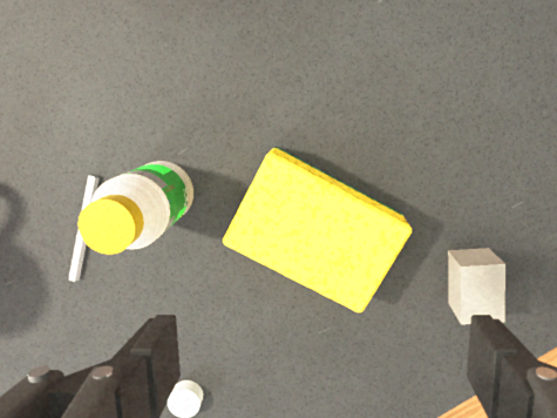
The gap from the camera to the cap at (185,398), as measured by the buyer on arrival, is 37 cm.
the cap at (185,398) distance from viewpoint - 37 cm
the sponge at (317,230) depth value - 30.3 cm
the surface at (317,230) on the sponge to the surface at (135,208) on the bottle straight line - 11.1 cm
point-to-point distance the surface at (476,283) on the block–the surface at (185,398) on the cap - 23.2 cm
